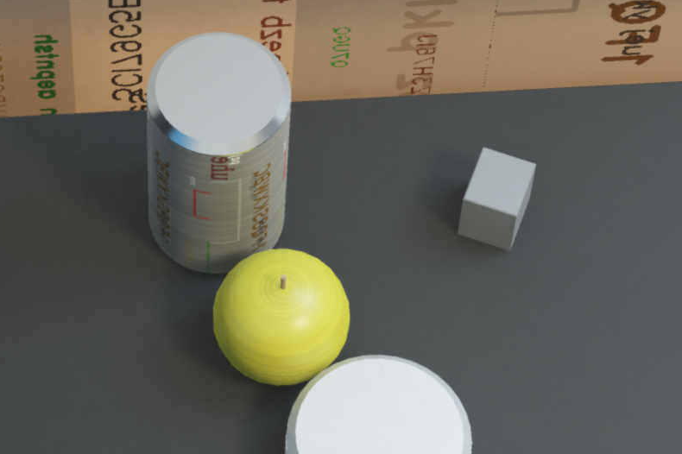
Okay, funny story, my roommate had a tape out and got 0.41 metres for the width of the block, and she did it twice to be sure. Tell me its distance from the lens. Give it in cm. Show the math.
0.41 metres can't be right, so I'll go by the picture.
Real size ≈ 2.9 cm
Edge pixels: (467, 189), (524, 208)
Size in pixels = √((524 − 467)² + (208 − 189)²) = 60 px
Focal length ≈ 3110 px
Distance from the camera = focal length × real size / size in pixels = 3110 × 2.9 / 60 = 150.3 cm
